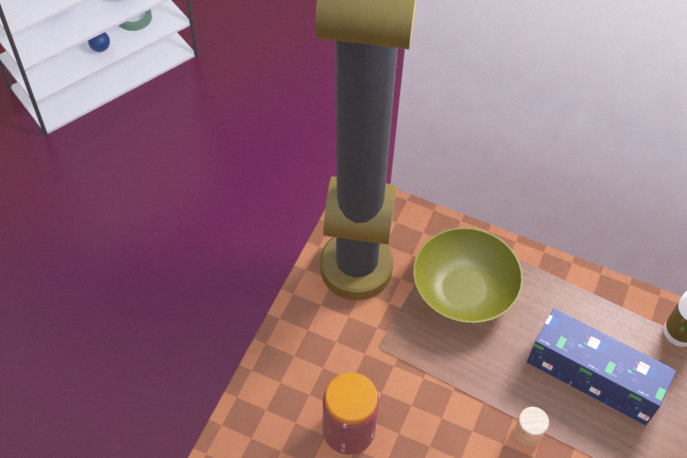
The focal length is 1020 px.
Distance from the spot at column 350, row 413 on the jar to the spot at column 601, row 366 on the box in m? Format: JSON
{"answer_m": 0.39}
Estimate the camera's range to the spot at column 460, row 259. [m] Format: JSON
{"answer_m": 1.68}
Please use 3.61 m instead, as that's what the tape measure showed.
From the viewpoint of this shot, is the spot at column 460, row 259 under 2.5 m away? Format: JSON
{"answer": false}
